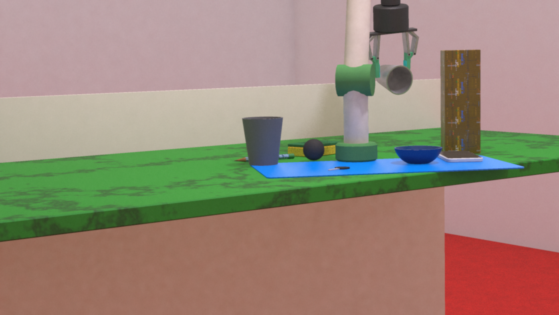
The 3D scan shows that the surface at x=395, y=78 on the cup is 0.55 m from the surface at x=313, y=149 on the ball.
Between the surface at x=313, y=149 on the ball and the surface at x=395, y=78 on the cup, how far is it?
It comes to 0.55 m.
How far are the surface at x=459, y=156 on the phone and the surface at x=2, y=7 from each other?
I get 3.39 m.
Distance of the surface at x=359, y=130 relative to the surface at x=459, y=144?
0.26 m
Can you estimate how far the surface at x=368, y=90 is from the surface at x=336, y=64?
It comes to 3.68 m.
